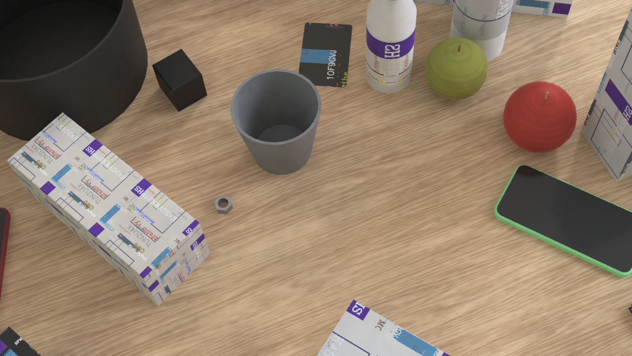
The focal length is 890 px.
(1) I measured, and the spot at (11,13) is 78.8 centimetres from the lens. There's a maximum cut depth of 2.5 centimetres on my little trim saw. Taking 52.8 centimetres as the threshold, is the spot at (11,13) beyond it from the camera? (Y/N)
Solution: Y.
